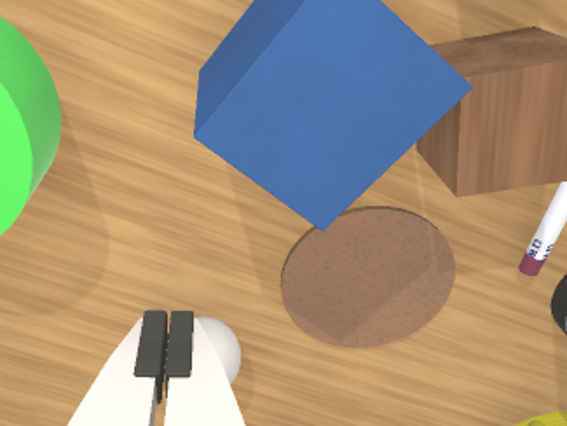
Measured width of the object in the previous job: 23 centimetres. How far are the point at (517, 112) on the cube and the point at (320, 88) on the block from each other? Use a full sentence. The Euclidean distance from the point at (517, 112) on the cube to the point at (320, 88) on the block measures 8.9 centimetres.
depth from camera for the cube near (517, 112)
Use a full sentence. The depth of the cube near (517, 112) is 21.7 centimetres.
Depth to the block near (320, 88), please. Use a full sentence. Measured from the camera, the block near (320, 88) is 16.8 centimetres away.
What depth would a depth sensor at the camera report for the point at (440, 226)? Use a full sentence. The depth at the point at (440, 226) is 29.9 centimetres.
